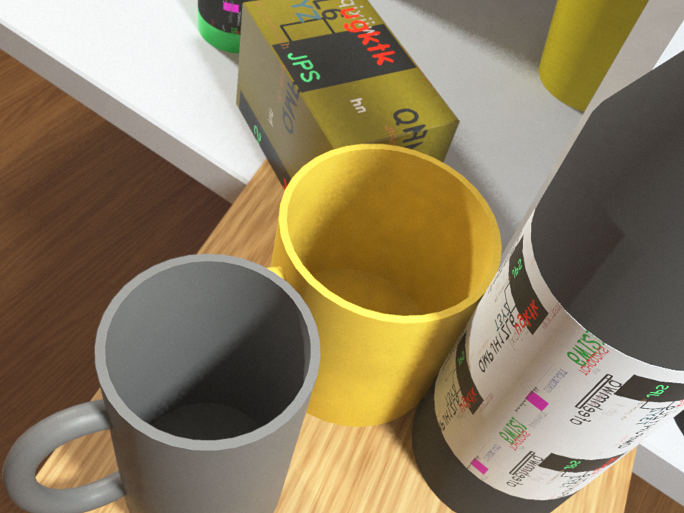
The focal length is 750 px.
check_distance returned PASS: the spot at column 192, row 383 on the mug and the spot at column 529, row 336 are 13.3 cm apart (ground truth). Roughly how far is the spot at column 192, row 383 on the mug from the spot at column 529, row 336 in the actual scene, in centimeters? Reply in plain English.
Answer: Straight-line distance, the spot at column 192, row 383 on the mug to the spot at column 529, row 336: 13.3 cm.
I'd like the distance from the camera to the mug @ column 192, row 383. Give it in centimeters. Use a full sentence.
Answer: Relative to the camera, the mug @ column 192, row 383 sits at a depth of 27.9 cm.
